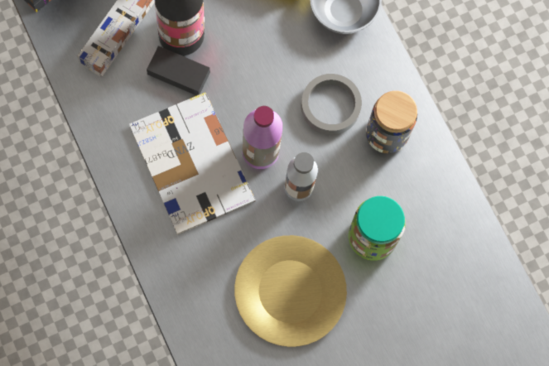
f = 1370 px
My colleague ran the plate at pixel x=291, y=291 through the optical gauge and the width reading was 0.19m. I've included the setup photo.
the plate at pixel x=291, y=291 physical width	0.19m.
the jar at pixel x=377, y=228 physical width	0.08m.
